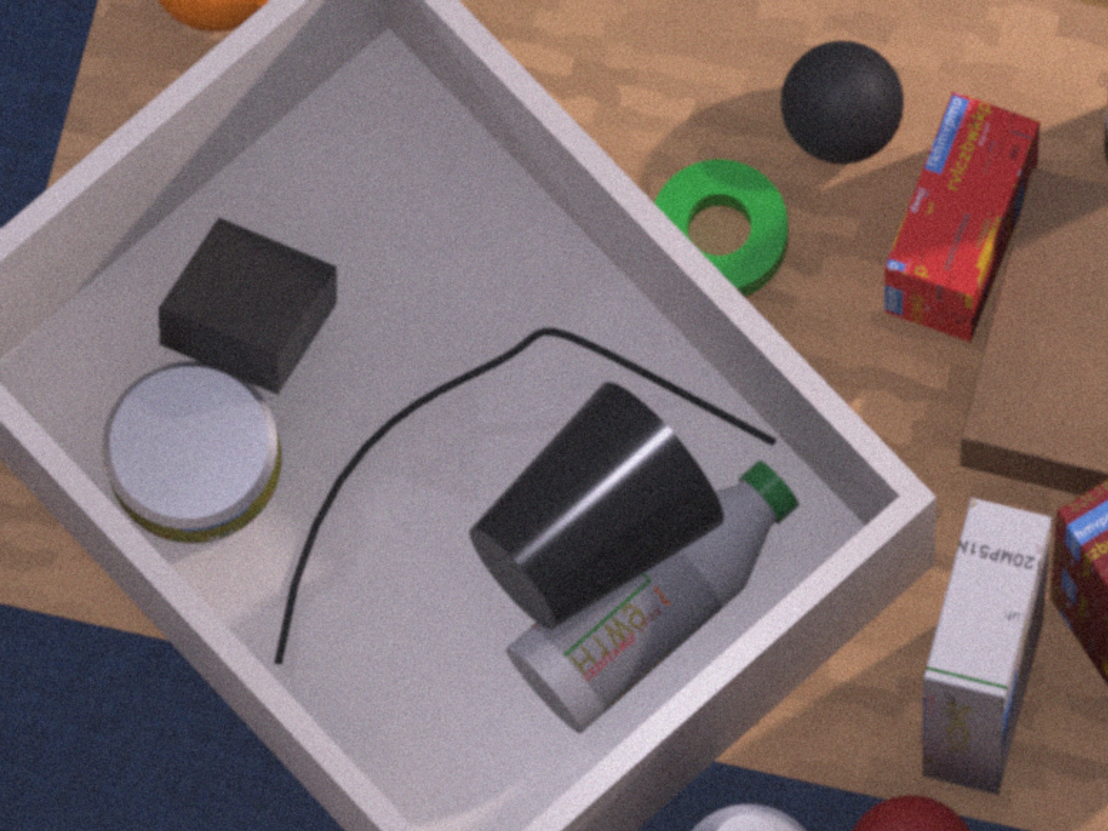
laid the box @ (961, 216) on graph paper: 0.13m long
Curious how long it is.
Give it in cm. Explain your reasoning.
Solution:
Actual size = 13.0 cm (given)
Answer: 13.0 cm
